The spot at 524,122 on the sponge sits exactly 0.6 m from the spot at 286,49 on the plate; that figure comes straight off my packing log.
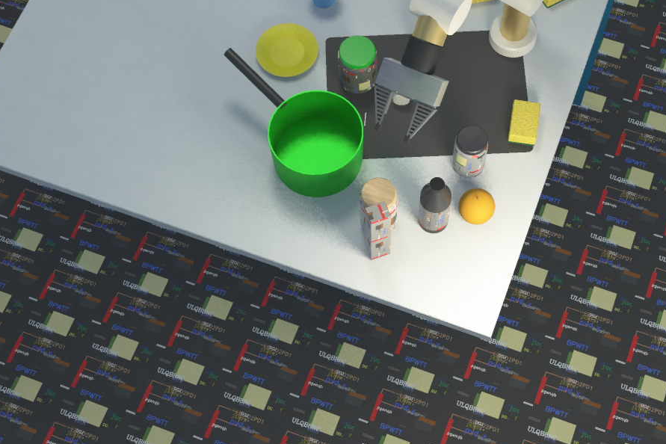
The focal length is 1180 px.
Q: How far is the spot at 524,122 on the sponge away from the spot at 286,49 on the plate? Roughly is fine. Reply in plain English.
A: As the crow flies, the spot at 524,122 on the sponge to the spot at 286,49 on the plate is 0.6 m.
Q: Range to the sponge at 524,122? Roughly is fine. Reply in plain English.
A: The z-distance from the camera to the sponge at 524,122 is 2.7 m.
